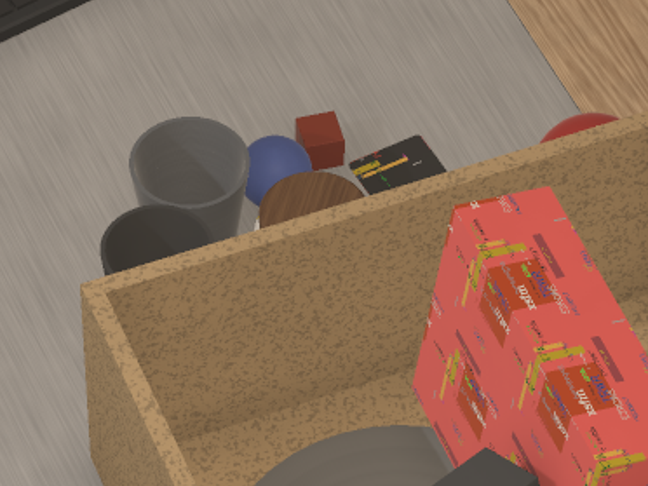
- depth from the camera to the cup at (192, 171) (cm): 283
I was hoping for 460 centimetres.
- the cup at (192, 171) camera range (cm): 283
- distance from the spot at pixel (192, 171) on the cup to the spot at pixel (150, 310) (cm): 21
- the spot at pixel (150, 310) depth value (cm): 263
